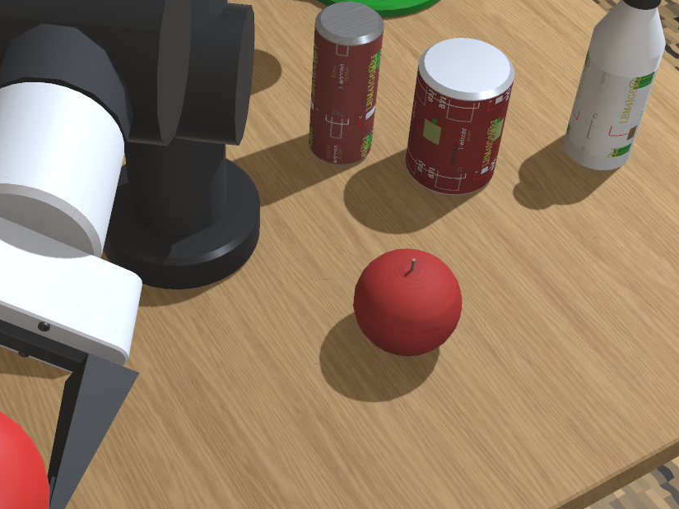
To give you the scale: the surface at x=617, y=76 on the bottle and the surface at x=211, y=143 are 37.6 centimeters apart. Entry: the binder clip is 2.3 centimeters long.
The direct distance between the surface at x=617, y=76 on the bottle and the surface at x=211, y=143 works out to 37.6 centimeters.
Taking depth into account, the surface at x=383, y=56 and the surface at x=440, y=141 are 21.7 centimeters apart.
